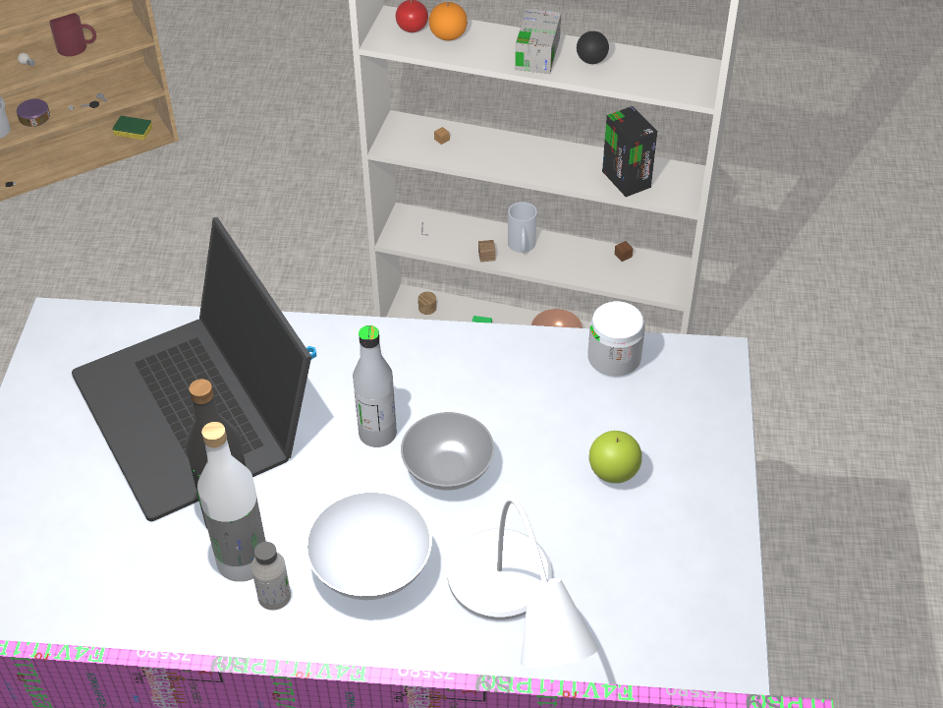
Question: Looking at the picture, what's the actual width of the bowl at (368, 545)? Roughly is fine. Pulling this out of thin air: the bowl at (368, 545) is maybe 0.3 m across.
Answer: around 0.2 m

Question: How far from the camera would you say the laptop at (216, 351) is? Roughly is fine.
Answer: around 2.3 m

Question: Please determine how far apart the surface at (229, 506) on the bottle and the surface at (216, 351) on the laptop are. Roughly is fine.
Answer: around 0.5 m

